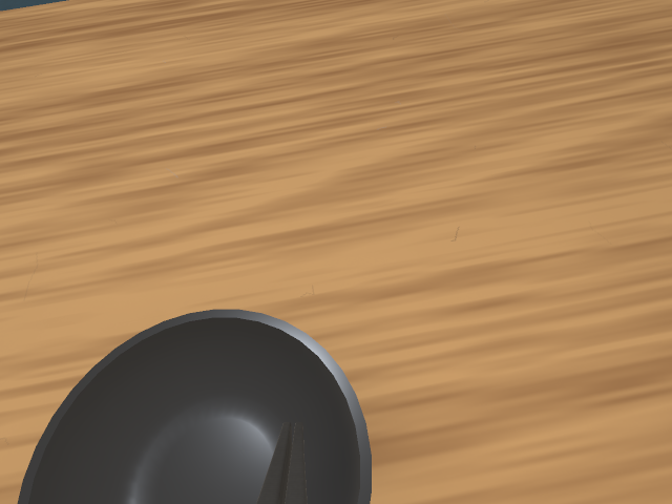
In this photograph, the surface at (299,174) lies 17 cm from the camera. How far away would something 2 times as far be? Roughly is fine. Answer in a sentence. It works out to 34 cm.
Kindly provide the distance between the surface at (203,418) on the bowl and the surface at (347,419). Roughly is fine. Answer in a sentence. It comes to 4 cm.
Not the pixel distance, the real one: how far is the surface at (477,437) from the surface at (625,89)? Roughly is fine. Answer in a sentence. It comes to 16 cm.
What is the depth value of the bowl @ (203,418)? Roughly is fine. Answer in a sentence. It's 12 cm away.
